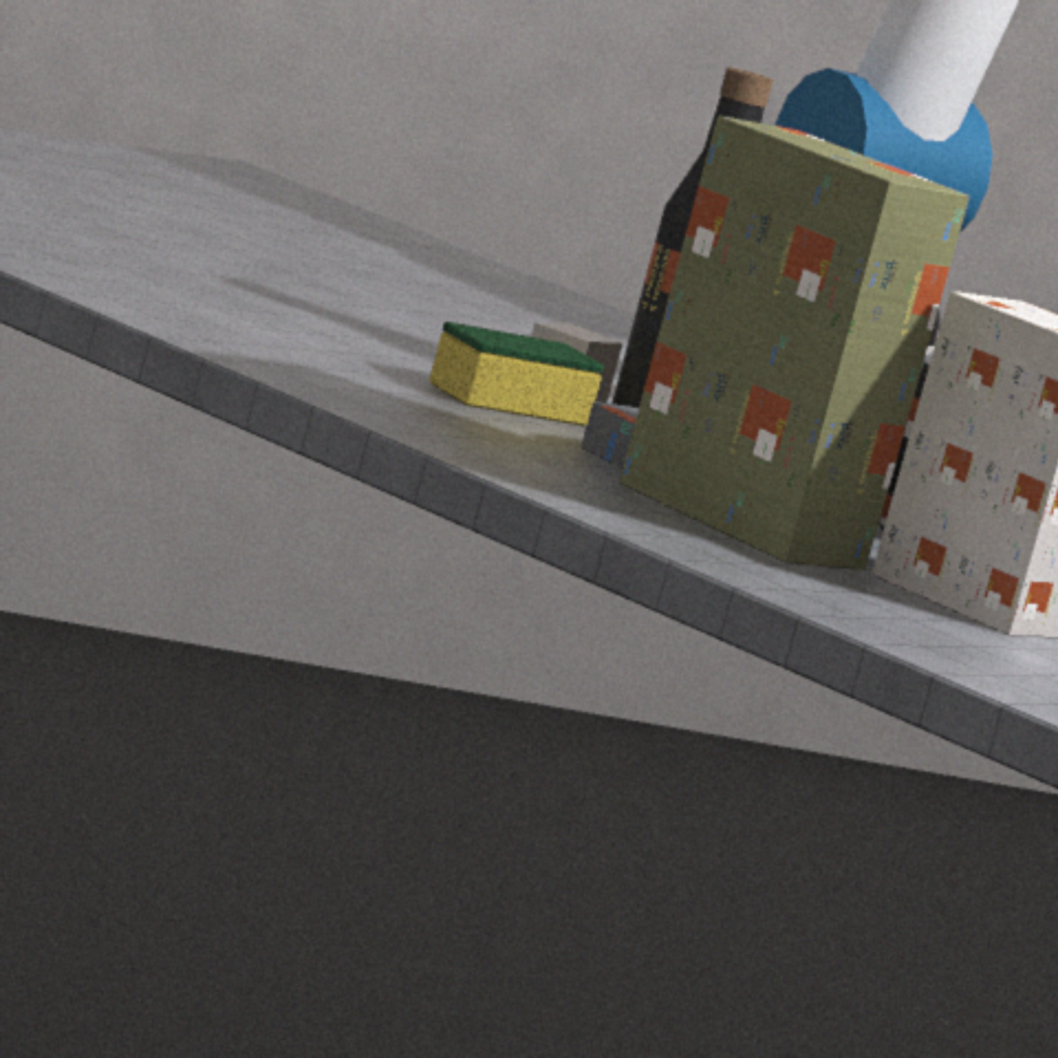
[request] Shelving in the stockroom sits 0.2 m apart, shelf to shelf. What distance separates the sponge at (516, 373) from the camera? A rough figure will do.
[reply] 2.9 m.
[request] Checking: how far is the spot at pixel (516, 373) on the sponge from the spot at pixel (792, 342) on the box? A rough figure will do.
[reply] 0.3 m.
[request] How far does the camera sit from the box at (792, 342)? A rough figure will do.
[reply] 2.7 m.
